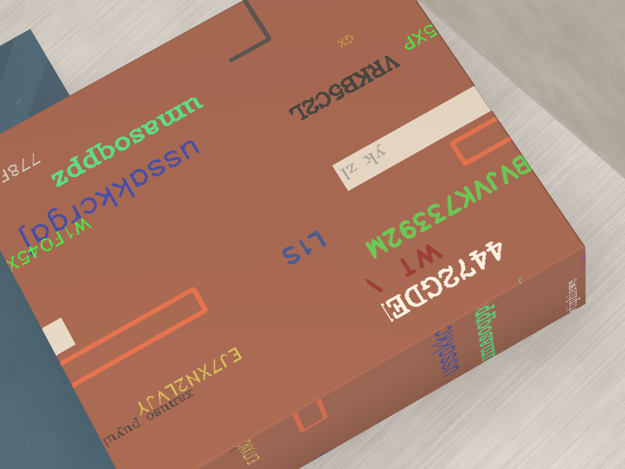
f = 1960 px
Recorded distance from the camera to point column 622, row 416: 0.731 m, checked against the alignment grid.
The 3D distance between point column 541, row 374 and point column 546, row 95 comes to 0.407 m.
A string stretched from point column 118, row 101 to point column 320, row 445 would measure 0.151 m.
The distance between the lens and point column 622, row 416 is 0.731 m.
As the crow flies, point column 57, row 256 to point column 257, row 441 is 0.103 m.
